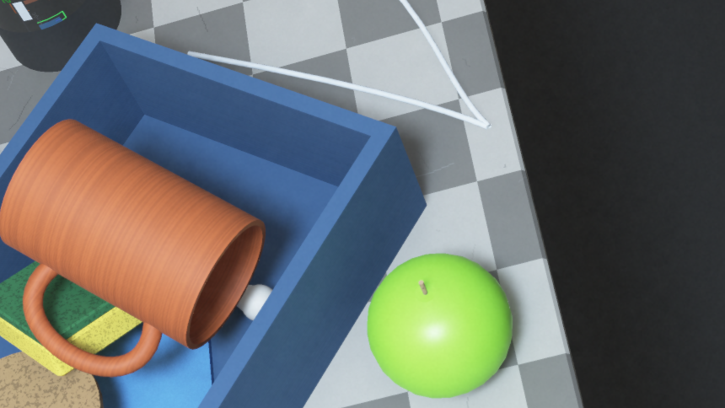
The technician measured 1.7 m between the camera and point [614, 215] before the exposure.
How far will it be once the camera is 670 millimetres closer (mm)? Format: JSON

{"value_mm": 1030}

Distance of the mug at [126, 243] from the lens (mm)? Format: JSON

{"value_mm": 810}

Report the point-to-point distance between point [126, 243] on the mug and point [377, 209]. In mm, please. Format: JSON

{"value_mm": 139}

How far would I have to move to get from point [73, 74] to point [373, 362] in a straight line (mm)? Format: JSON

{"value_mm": 235}

